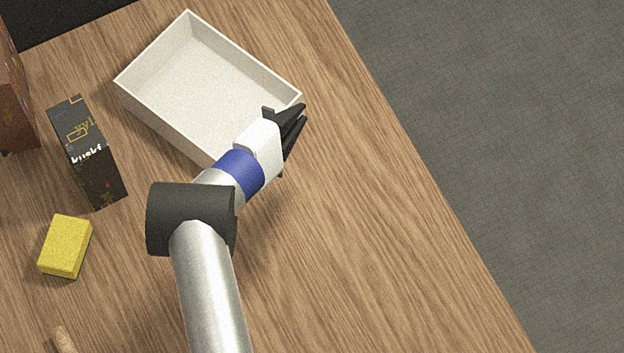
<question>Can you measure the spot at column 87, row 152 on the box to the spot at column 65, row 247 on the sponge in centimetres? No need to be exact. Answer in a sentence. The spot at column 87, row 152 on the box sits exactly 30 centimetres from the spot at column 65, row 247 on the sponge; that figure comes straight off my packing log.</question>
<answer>Between the spot at column 87, row 152 on the box and the spot at column 65, row 247 on the sponge, the distance is 30 centimetres.</answer>
